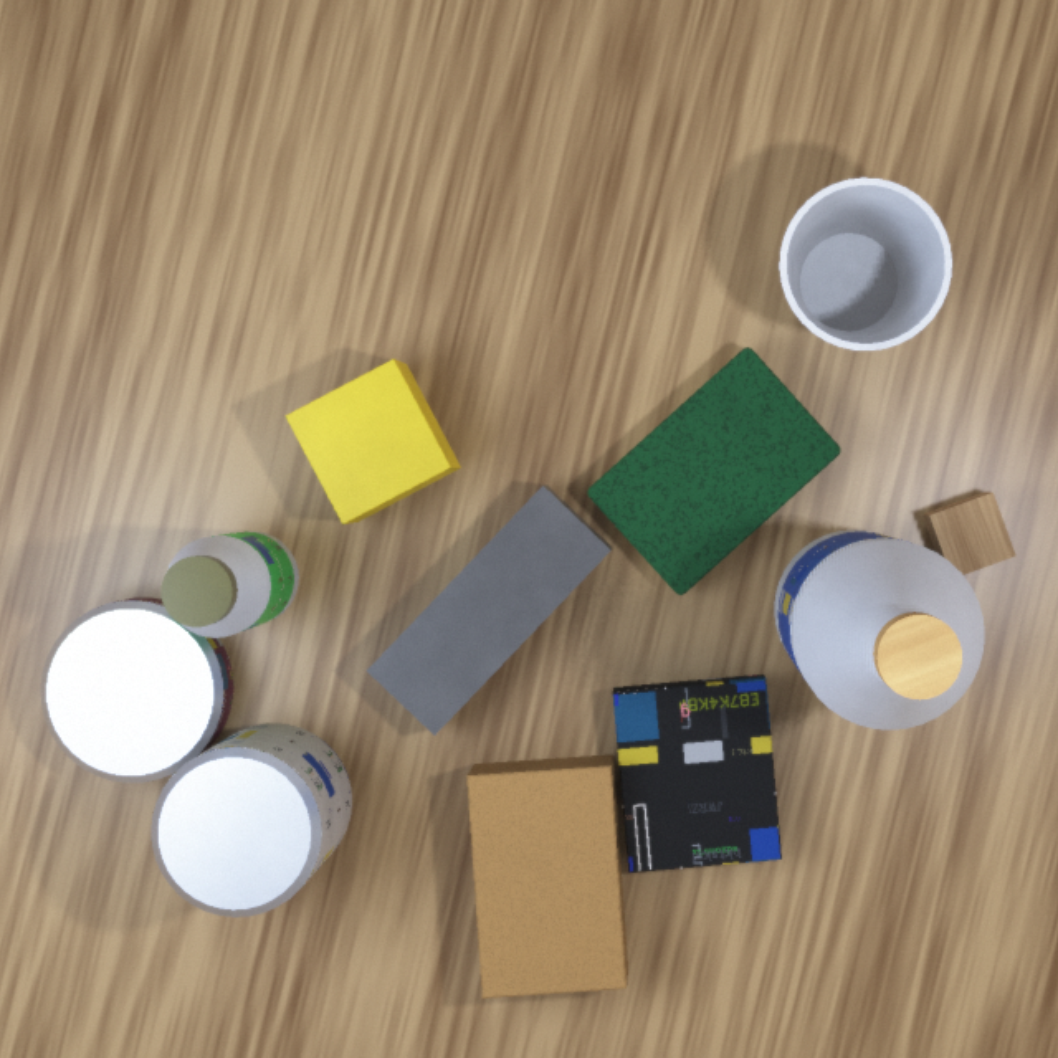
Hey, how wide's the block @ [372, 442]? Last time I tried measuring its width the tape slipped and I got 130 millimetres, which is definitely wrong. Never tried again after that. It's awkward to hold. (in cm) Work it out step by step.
Depth ≈ 109.4 cm
Edges: (315, 472), (430, 411)
Span in pixels = √((430 − 315)² + (472 − 411)²) = 130 px
Focal length ≈ 2410 px
Actual span = depth × span in pixels / focal length = 109.4 × 130 / 2410 = 5.9 cm
